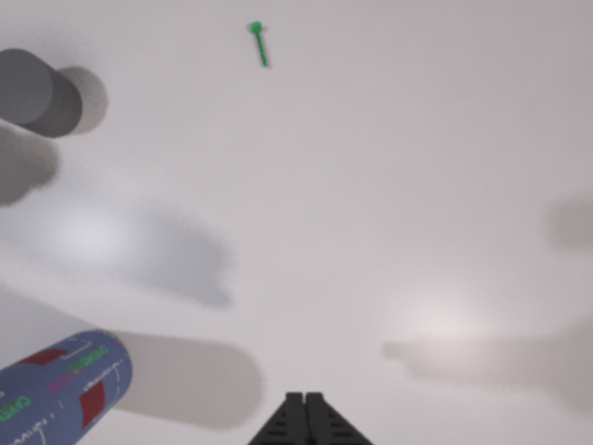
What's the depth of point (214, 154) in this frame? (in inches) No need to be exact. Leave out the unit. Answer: 9
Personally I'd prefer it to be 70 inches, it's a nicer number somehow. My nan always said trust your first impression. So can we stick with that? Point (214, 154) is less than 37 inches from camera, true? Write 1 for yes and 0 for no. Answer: 1
